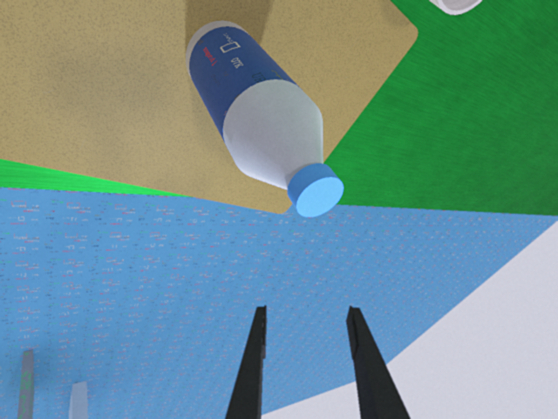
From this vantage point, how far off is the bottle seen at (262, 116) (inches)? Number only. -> 7.9
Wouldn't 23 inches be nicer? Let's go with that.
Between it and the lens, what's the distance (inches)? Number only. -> 7.9
